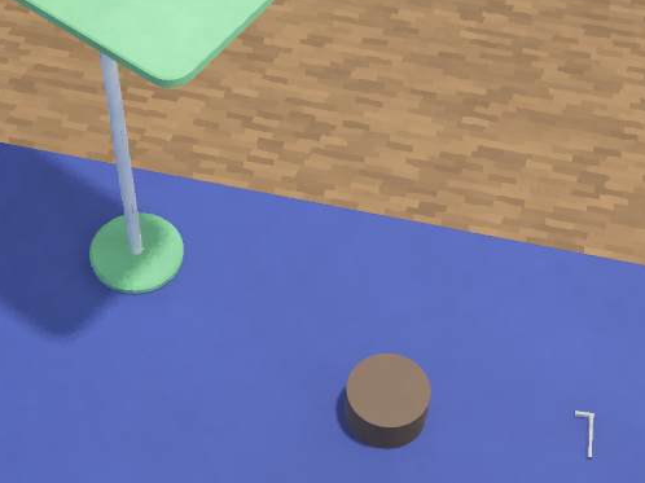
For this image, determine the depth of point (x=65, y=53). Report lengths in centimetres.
200.2cm.
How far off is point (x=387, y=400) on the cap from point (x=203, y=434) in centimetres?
11.9cm.
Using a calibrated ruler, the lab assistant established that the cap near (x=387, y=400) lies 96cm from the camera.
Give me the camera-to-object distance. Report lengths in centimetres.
96cm.
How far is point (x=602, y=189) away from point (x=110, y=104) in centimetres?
119.7cm.
